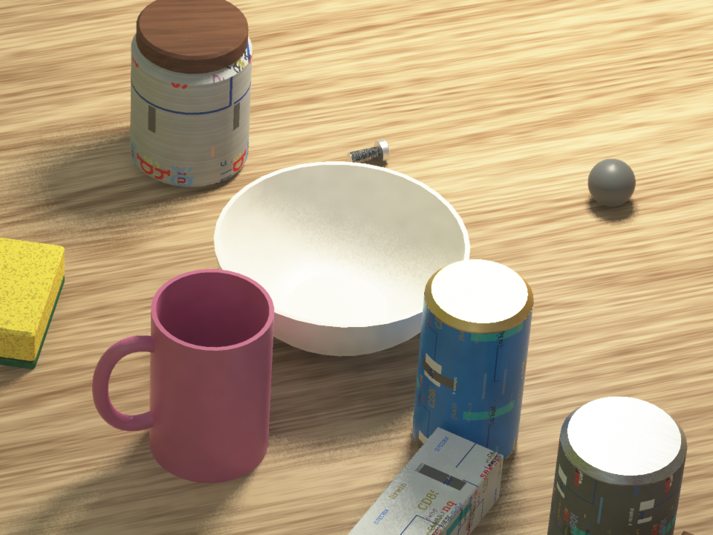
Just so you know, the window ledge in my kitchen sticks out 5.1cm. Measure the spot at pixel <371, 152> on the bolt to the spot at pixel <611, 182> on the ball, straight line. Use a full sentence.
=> The straight-line distance between the spot at pixel <371, 152> on the bolt and the spot at pixel <611, 182> on the ball is 17cm.
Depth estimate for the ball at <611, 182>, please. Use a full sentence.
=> The camera is separated from the ball at <611, 182> by 220cm.
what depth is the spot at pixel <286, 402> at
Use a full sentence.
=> The depth of the spot at pixel <286, 402> is 206cm.
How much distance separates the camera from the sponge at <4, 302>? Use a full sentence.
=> The range from the camera to the sponge at <4, 302> is 207cm.
